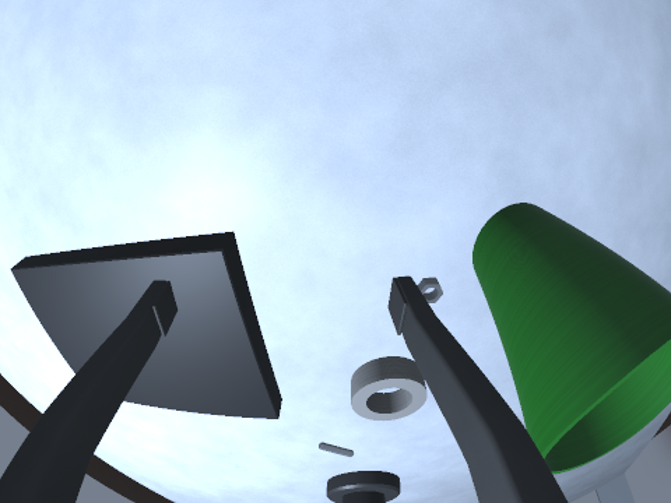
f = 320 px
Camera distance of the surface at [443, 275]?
17.2 centimetres
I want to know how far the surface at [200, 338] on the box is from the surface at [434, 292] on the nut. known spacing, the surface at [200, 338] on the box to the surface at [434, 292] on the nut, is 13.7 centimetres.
13.7 centimetres
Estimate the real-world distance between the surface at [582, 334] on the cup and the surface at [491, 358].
15.2 centimetres
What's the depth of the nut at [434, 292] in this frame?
17.6 centimetres
